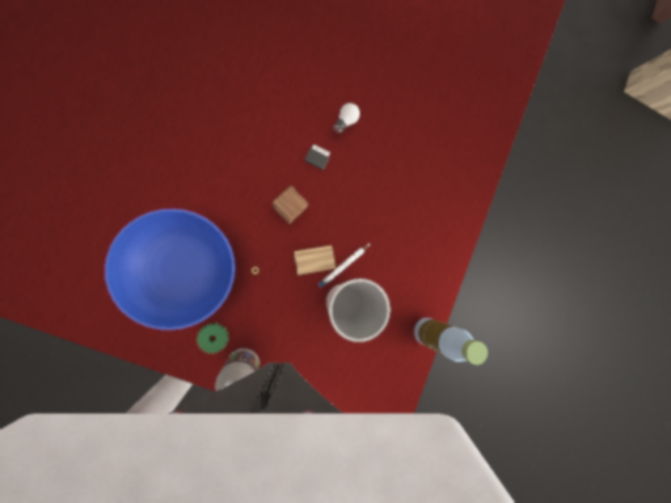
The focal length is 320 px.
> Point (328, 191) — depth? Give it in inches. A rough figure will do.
22 inches
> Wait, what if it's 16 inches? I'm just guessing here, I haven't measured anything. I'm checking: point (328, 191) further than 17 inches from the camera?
yes
